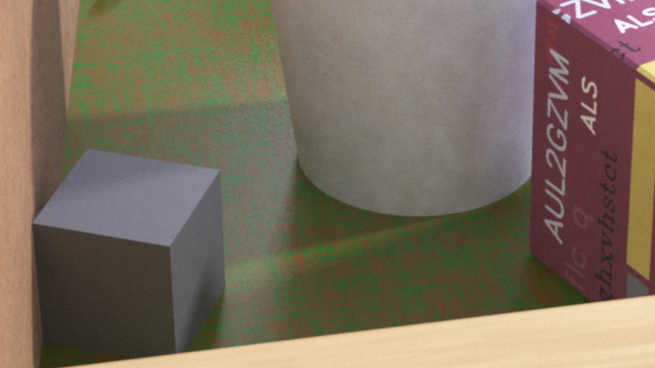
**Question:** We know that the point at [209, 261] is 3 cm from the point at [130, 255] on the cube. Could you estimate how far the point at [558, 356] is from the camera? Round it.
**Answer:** roughly 32 cm

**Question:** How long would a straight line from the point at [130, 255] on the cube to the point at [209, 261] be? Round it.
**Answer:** 3 cm

